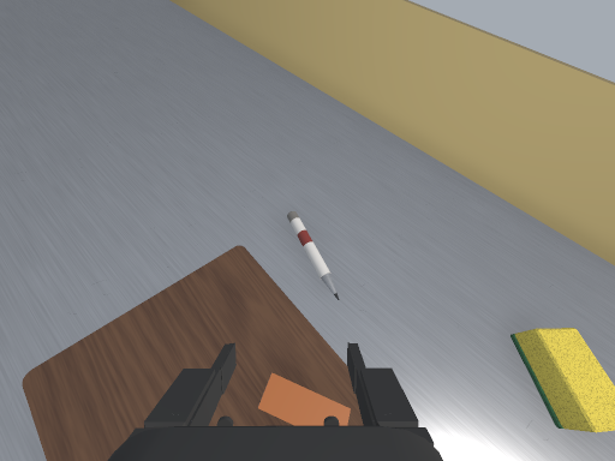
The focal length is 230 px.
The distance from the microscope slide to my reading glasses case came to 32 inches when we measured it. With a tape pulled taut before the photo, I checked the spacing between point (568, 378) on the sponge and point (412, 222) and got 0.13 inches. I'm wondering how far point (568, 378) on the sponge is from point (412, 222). That 0.13 inches doesn't fit this picture. I'd estimate 10 inches.
